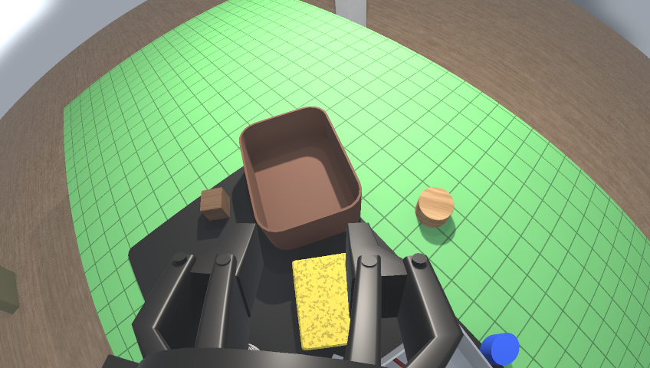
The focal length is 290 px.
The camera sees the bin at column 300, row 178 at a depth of 41.3cm.
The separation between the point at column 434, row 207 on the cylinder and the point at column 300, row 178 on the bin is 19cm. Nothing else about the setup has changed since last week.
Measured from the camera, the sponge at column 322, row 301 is 29.5cm away.
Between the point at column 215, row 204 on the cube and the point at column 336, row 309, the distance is 21cm.
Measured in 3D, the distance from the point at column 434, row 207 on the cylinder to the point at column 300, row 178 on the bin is 19cm.
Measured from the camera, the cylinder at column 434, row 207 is 35.7cm away.
